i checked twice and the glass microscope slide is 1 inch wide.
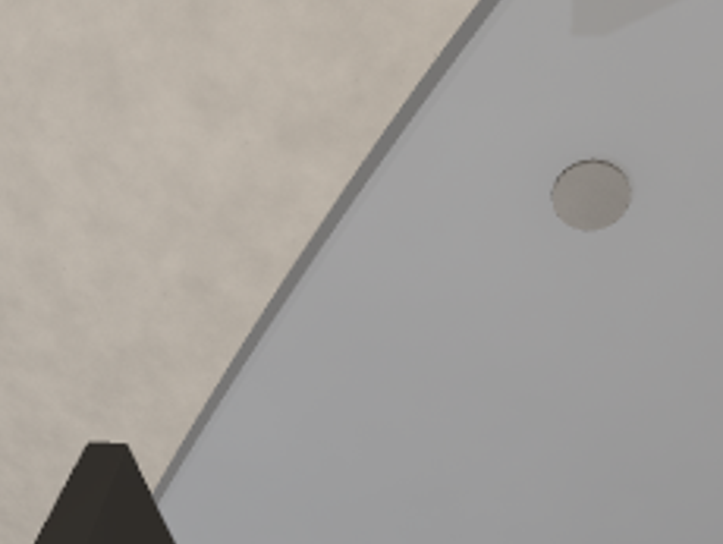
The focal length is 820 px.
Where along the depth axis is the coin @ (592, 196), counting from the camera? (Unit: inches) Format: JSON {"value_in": 7.5}
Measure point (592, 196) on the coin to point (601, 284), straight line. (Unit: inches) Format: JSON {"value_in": 1.1}
